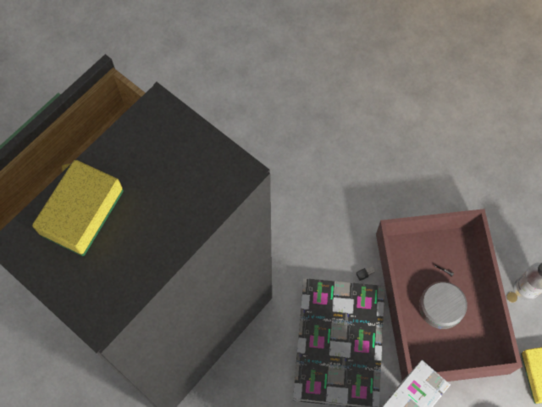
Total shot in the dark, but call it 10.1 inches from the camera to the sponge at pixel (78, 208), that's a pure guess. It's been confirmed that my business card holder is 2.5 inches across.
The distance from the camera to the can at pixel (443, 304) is 56 inches.
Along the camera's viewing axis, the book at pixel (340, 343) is 55.2 inches out.
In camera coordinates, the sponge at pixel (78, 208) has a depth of 34.9 inches.
